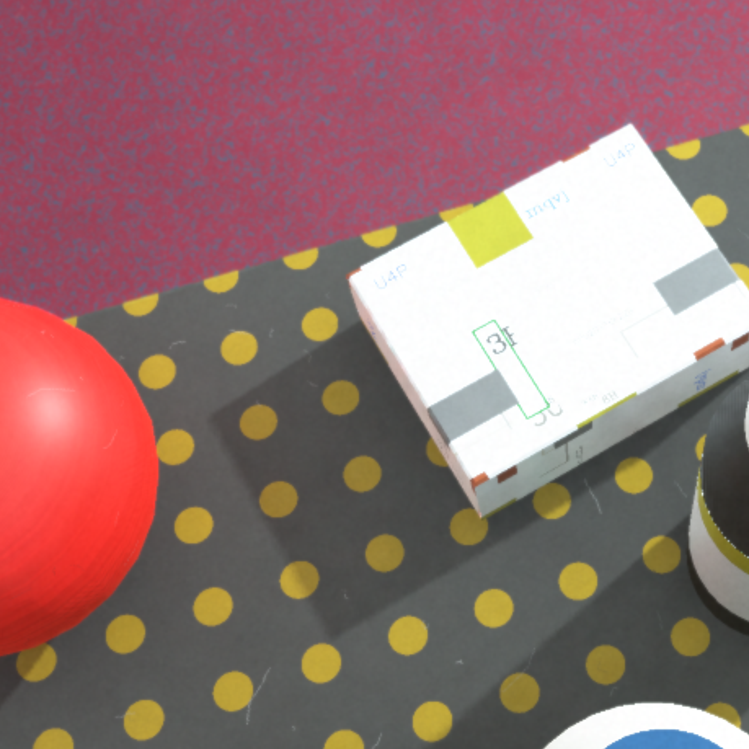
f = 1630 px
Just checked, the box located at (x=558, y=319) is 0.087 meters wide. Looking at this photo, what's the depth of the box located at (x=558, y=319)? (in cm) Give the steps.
Real size: about 8.7 cm (given)
Edge pixels: (409, 400), (705, 230)
Size in the image = sqrt((705 - 409)^2 + (400 - 230)^2) = 341 px
Distance from the camera = focal length * real size / size in the image = 1630 * 8.7 / 341 = 41.6 cm
